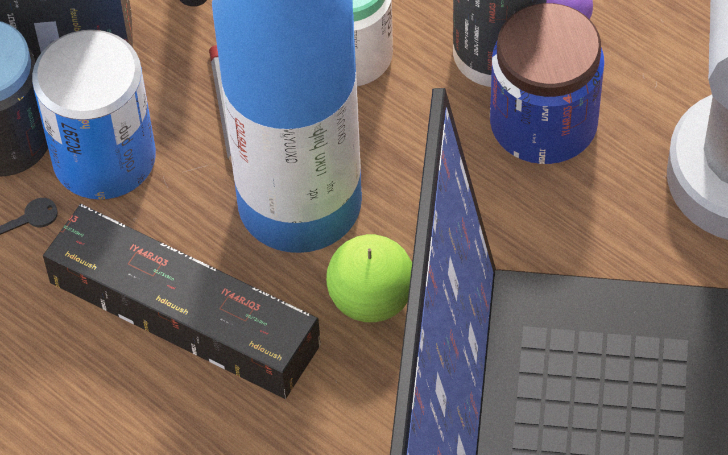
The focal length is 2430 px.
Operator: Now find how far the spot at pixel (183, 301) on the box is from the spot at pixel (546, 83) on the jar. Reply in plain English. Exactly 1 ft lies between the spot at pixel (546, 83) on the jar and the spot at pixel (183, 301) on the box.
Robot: Measured point to point, the spot at pixel (546, 83) on the jar and the spot at pixel (183, 301) on the box are 1 ft apart.
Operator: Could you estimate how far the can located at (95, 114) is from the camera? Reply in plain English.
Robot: The z-distance from the camera to the can located at (95, 114) is 5.7 ft.
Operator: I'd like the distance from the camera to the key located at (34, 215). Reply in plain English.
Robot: The depth of the key located at (34, 215) is 6 ft.
